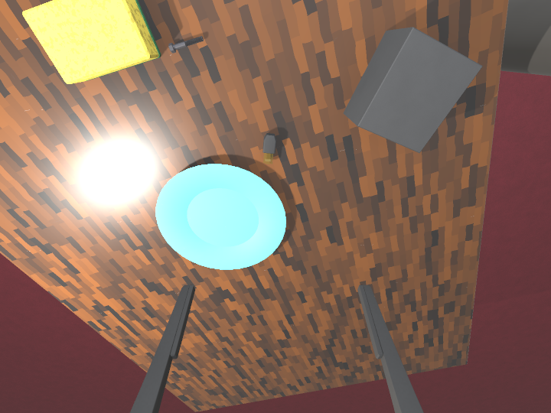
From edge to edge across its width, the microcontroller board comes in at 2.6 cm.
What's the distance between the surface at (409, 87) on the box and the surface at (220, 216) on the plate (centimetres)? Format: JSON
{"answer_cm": 28}
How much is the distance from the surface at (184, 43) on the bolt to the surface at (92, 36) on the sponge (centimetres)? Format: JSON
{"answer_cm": 8}
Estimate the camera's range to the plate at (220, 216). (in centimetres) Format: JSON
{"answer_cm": 38}
